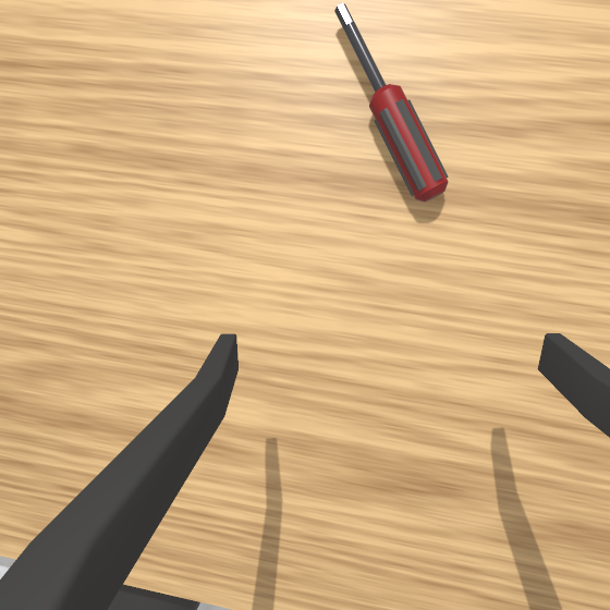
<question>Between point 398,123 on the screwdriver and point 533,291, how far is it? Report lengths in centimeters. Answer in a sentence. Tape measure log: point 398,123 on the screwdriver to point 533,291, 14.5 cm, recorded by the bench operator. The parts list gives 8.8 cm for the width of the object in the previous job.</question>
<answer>Measured point to point, point 398,123 on the screwdriver and point 533,291 are 14.5 centimeters apart.</answer>
